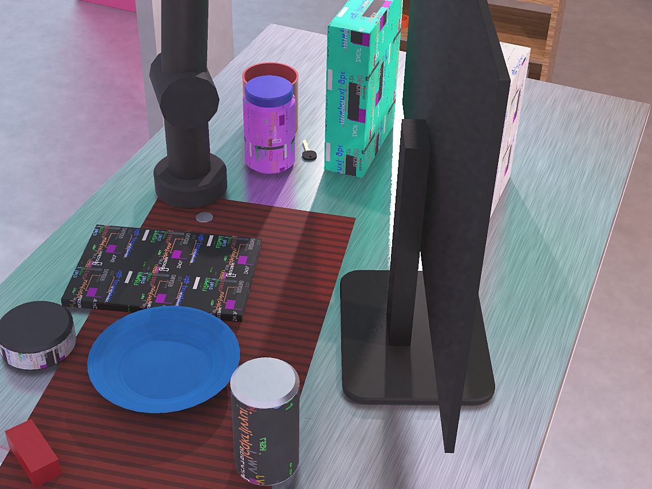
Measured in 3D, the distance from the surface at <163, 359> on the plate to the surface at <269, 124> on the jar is 396 mm.
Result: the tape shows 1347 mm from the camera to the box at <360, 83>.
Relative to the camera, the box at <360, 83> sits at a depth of 1347 mm.
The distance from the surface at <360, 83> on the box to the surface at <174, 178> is 282 mm.
